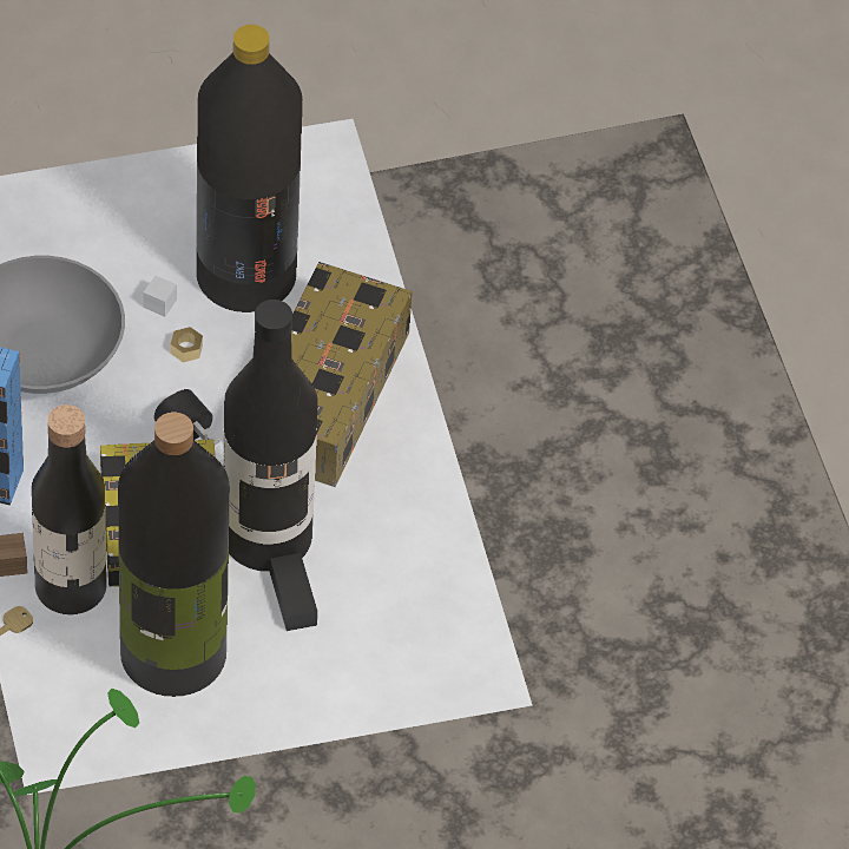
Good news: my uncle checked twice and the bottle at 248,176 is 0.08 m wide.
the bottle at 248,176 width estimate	0.08 m
